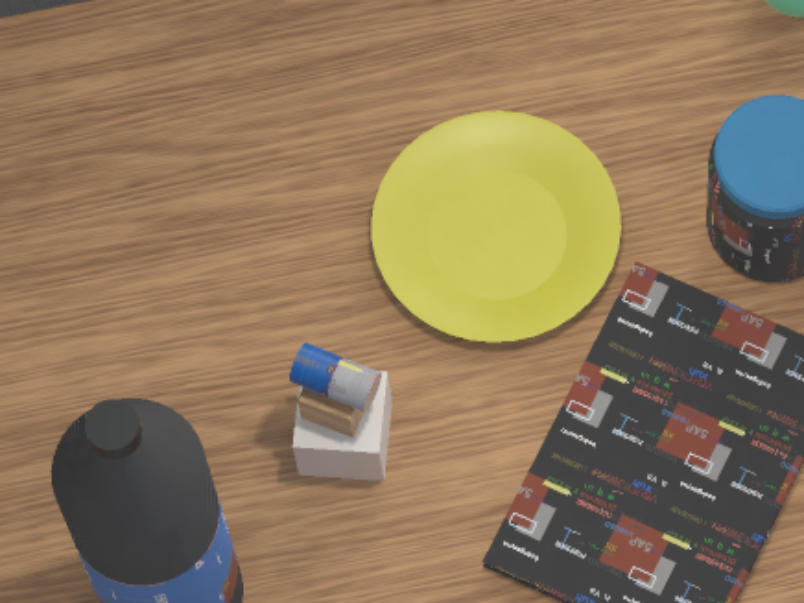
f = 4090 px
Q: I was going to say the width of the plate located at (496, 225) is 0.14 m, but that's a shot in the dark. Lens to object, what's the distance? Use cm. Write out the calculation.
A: Physical size ~ 15.7 cm
Edge pixels: (411, 311), (580, 142)
Size in the image = sqrt((580 - 411)**2 + (311 - 142)**2) = 239 px
Distance from the camera = focal length * physical size / size in the image = 4090 * 15.7 / 239 = 268.7 cm
